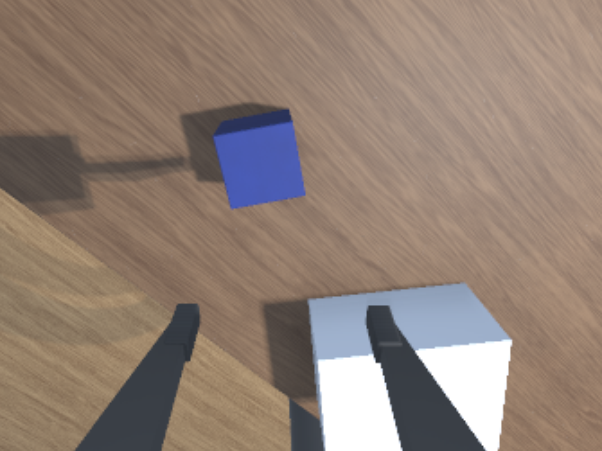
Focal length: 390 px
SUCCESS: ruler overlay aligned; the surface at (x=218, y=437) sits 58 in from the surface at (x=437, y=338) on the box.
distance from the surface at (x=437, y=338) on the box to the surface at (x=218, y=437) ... 58 in
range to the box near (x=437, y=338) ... 10.5 in
